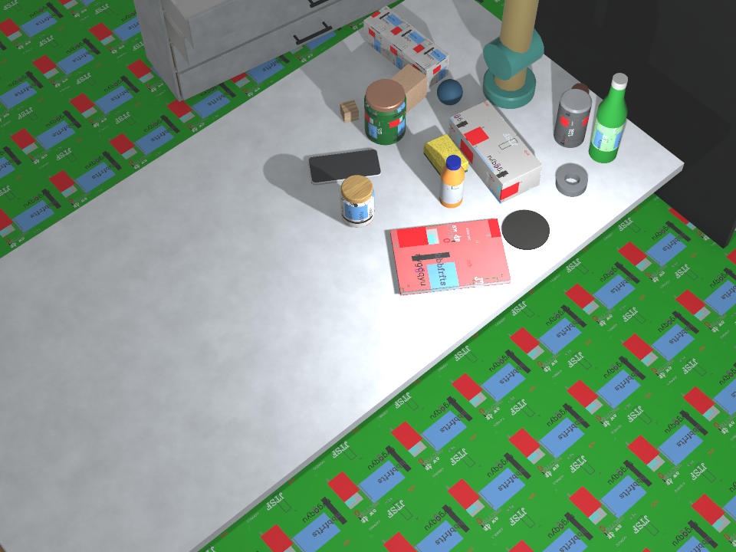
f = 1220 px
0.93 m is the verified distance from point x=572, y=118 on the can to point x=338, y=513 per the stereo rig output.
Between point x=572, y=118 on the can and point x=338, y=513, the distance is 0.93 m.
